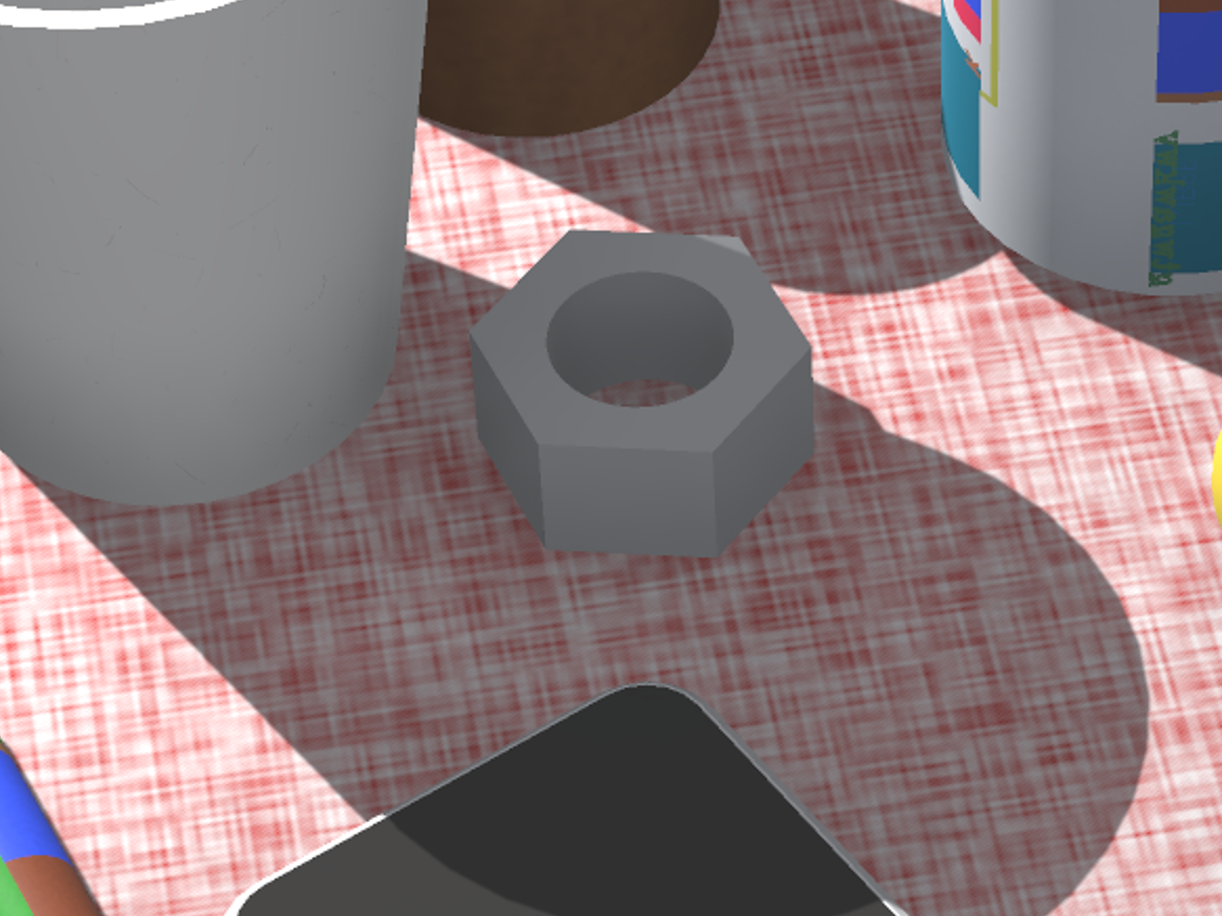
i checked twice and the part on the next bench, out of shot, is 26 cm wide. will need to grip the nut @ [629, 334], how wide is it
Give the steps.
Distance ≈ 76.0 cm
Opposite edges: (474, 386), (811, 401)
Size in pixels = √((811 − 474)² + (401 − 386)²) = 337 px
Focal length ≈ 5890 px
Actual size = distance × size in pixels / focal length = 76.0 × 337 / 5890 = 4.3 cm
